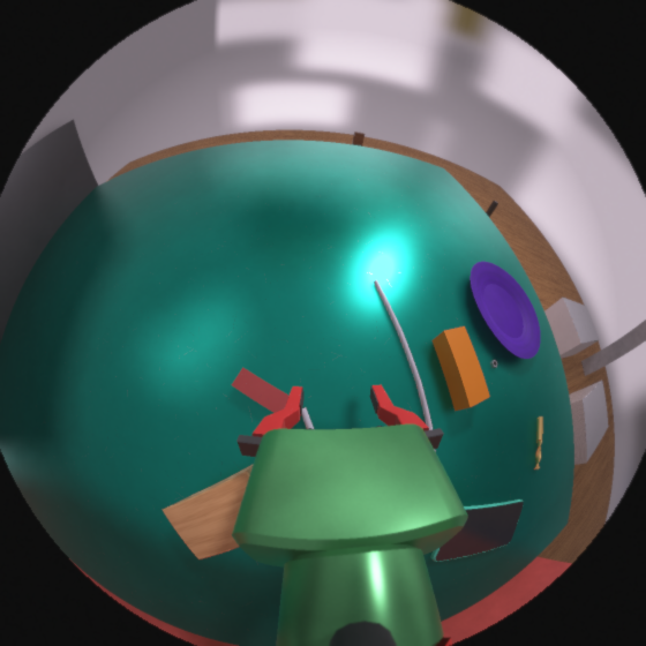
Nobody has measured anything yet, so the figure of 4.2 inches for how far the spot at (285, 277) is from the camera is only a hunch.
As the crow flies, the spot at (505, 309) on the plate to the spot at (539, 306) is 6.6 inches.
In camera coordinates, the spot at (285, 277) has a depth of 9.9 inches.
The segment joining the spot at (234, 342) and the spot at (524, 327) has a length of 17.3 inches.
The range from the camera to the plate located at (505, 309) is 10.5 inches.
